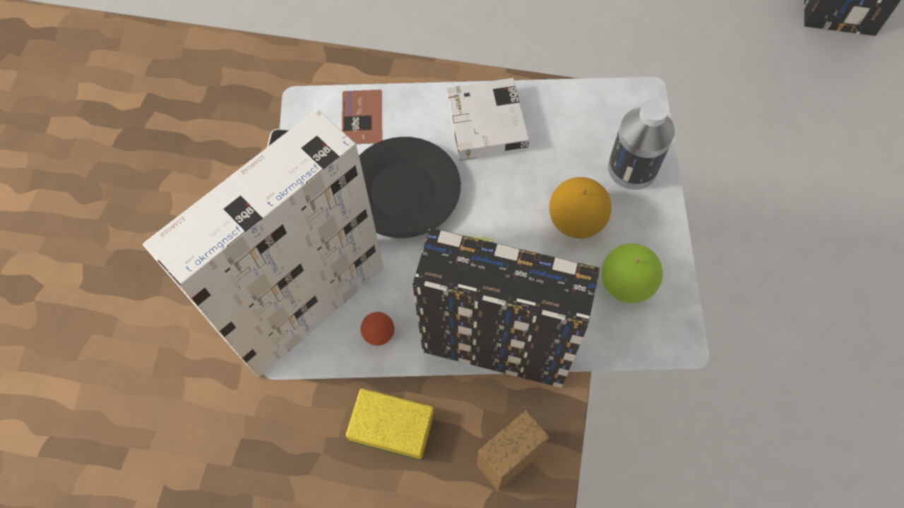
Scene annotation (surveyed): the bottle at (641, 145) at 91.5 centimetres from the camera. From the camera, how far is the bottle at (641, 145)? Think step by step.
Distance = 91.5 cm (given)
No estimate is needed, so the answer is 91.5 cm.
